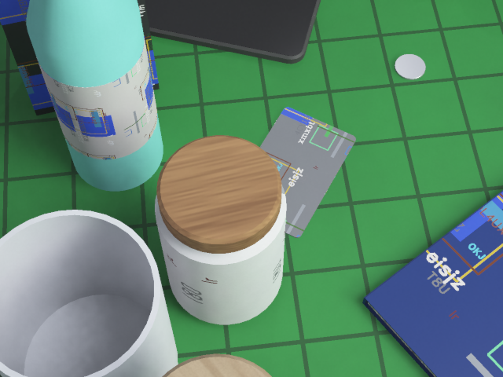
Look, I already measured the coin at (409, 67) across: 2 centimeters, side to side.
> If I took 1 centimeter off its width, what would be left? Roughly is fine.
1 centimeter
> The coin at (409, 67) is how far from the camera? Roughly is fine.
59 centimeters
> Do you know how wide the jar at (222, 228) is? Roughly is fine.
6 centimeters
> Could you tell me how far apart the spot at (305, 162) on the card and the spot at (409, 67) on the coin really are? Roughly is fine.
10 centimeters
